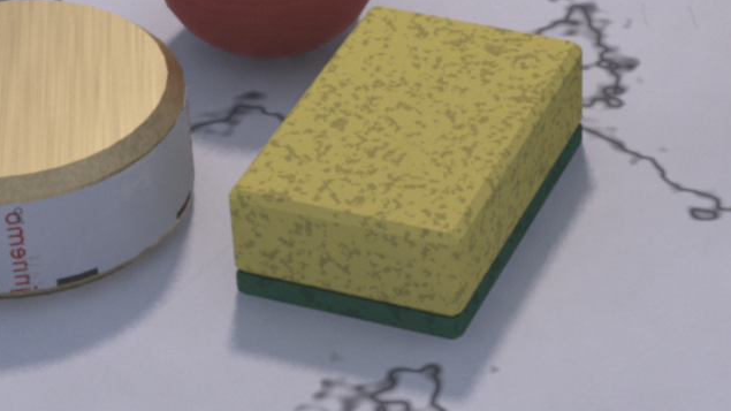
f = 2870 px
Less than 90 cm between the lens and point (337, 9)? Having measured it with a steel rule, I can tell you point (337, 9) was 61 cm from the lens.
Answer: yes
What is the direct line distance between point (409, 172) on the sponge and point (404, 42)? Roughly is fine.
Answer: 5 cm
